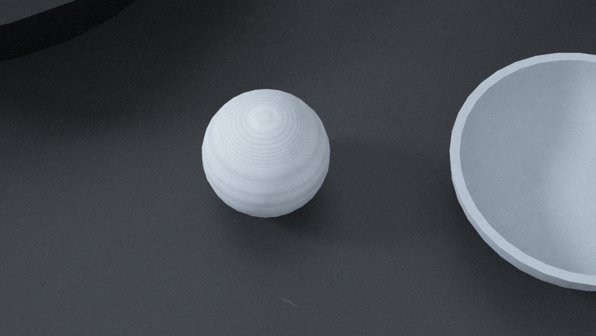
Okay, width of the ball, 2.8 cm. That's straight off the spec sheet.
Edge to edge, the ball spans 2.8 cm.
